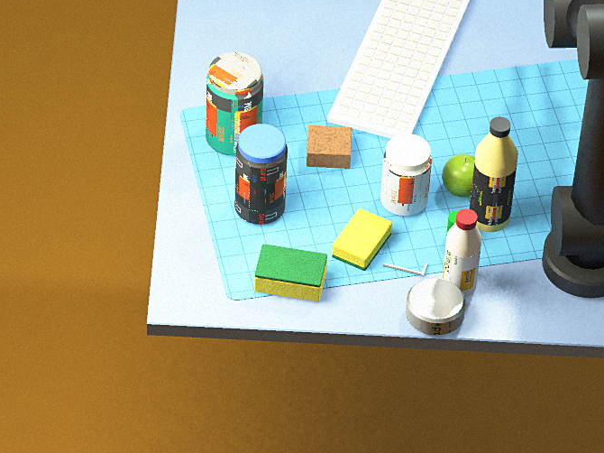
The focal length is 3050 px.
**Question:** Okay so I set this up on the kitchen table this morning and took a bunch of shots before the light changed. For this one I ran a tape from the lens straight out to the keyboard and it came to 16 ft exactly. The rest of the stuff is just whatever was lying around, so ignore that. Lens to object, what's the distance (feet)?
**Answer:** 16

